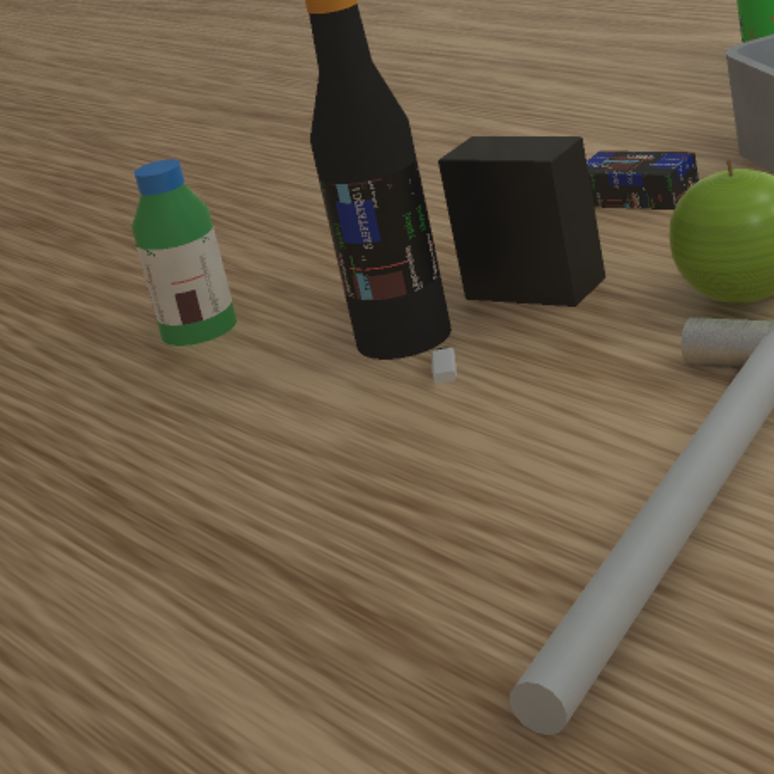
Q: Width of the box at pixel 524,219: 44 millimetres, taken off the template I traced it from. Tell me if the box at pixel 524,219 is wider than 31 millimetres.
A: Yes
